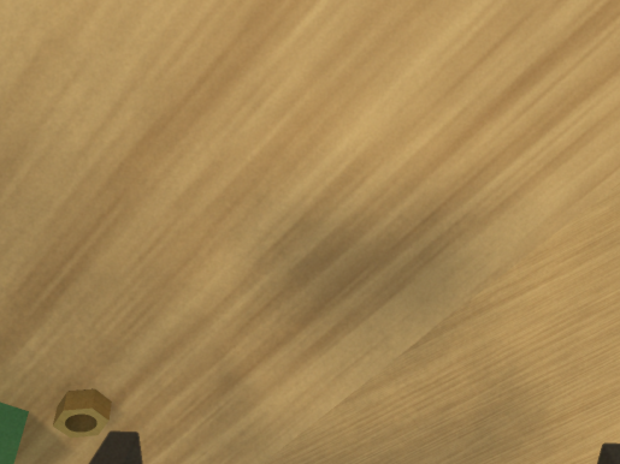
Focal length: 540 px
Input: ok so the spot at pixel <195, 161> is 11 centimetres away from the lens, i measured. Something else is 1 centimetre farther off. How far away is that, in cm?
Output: 12 centimetres
